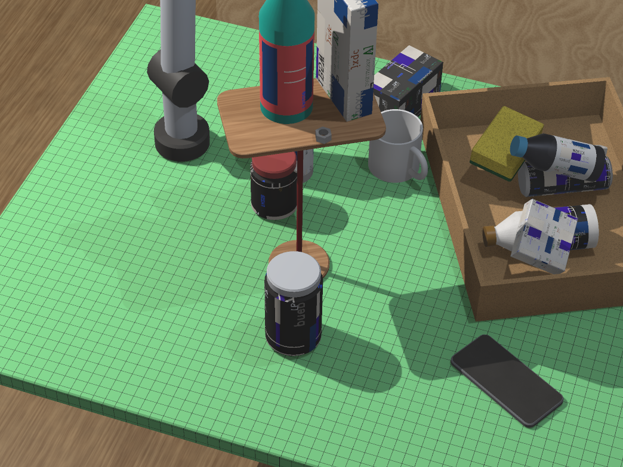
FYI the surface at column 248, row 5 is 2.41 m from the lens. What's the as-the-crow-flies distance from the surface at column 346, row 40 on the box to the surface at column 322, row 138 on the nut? Straight line: 0.11 m.
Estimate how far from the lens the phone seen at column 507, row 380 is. Depth: 1.64 m.
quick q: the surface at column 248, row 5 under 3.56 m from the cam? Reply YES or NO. YES
